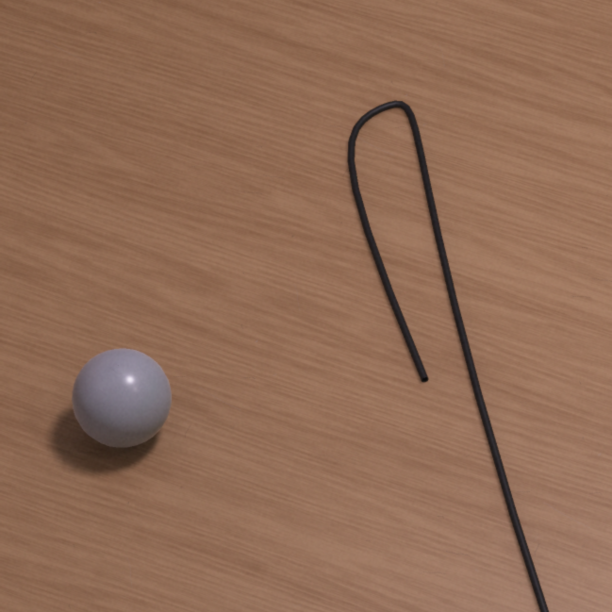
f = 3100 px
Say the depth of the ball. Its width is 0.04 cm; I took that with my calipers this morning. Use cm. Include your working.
0.04 cm can't be right, so I'll go by the picture.
Physical size: about 4.2 cm
Edge pixels: (72, 398), (171, 398)
Apparent size = 171 - 72 = 99 px
Distance from the camera = focal length * physical size / apparent size = 3100 * 4.2 / 99 = 131.5 cm
